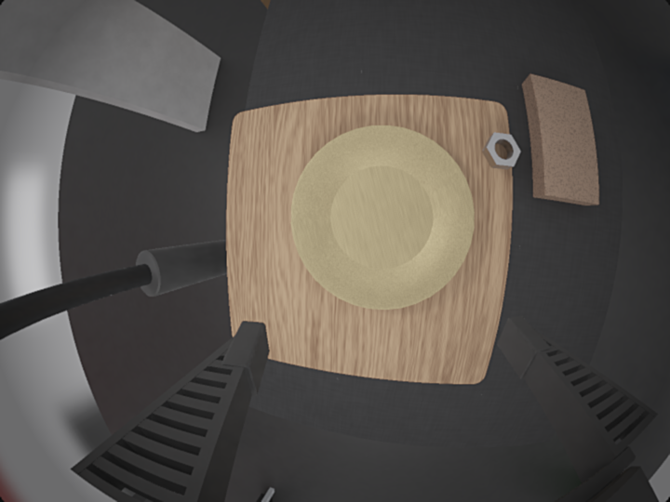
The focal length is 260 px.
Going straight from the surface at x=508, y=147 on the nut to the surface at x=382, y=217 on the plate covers 179 mm.
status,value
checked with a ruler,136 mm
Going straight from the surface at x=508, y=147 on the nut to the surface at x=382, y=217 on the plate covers 136 mm.
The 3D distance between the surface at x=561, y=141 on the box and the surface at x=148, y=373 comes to 2133 mm.
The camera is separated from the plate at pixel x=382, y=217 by 224 mm.
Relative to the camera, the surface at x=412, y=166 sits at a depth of 210 mm.
